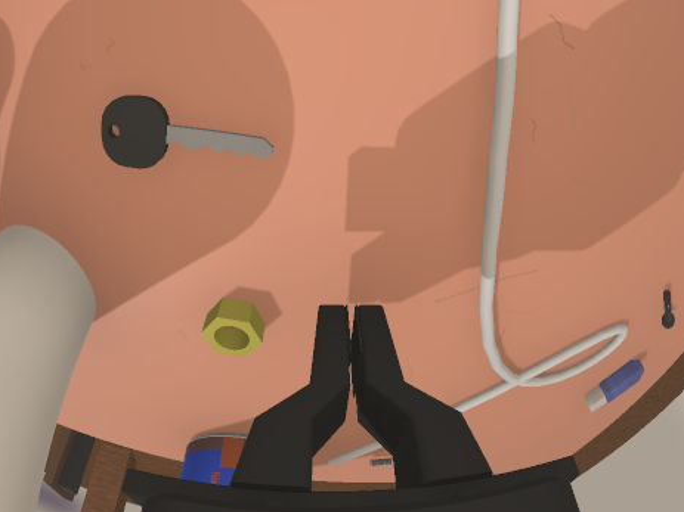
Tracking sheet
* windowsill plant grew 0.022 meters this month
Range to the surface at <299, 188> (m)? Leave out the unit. 0.098
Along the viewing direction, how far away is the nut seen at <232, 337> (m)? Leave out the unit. 0.126
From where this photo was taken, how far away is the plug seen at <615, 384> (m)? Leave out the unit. 0.177
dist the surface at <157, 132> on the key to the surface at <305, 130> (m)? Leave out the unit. 0.041
